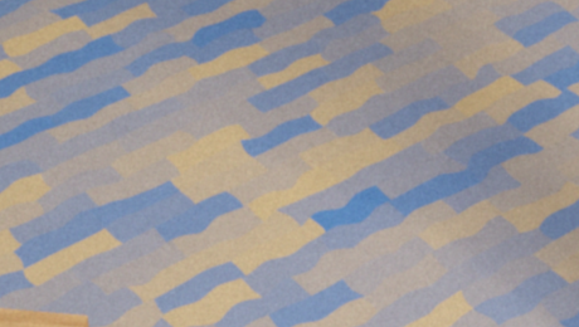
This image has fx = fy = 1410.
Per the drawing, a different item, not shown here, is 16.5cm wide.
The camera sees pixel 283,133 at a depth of 88.6cm.
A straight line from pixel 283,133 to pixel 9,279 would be 20cm long.
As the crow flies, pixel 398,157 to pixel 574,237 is 12cm.
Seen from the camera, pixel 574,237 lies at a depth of 81.9cm.
